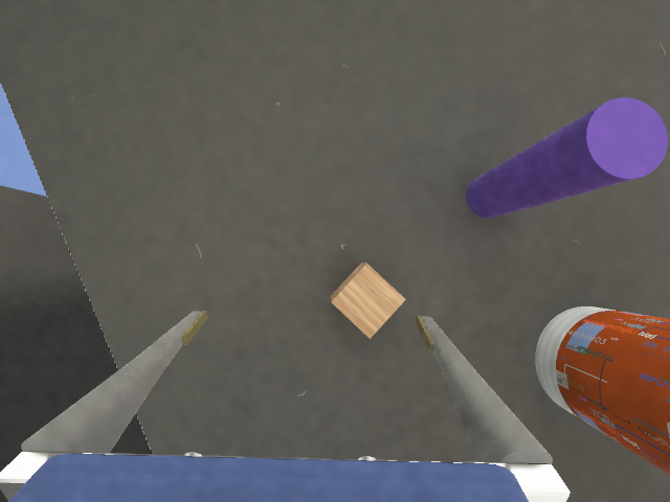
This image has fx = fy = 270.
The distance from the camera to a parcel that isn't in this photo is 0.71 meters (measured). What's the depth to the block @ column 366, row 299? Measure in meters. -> 0.137 meters.
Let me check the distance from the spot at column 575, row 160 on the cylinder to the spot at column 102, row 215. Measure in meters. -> They're about 0.238 meters apart.
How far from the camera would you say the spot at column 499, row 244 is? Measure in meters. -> Roughly 0.168 meters.
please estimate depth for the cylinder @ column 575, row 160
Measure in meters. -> The camera is 0.095 meters from the cylinder @ column 575, row 160.
